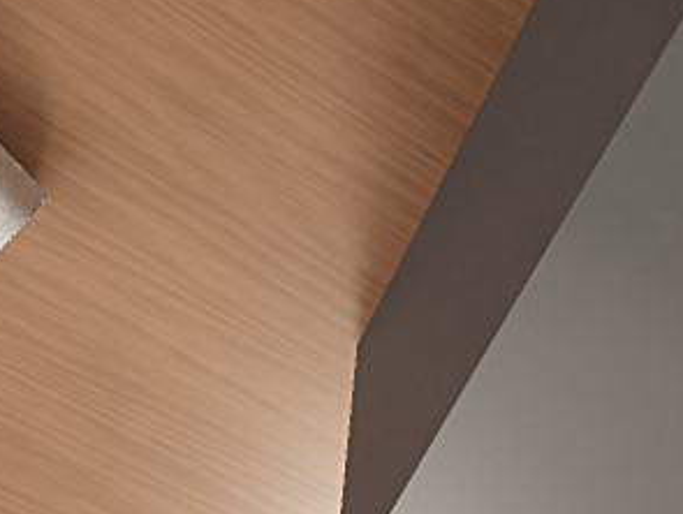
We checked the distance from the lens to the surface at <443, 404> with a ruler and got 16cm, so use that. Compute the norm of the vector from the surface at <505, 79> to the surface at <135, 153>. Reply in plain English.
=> I get 7.9cm.
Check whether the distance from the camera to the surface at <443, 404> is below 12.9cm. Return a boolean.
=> False
